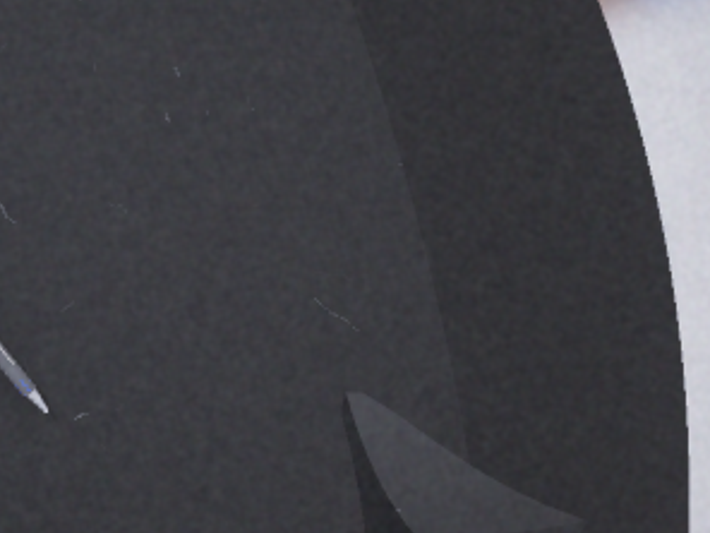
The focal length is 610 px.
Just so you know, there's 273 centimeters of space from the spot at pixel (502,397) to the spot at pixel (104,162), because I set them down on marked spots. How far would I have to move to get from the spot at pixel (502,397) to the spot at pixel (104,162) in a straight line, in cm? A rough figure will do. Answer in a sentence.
Measured point to point, the spot at pixel (502,397) and the spot at pixel (104,162) are 273 centimeters apart.
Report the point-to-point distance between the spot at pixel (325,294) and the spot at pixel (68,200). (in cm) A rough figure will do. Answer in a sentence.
The vector from the spot at pixel (325,294) to the spot at pixel (68,200) has a length of 25 centimeters.
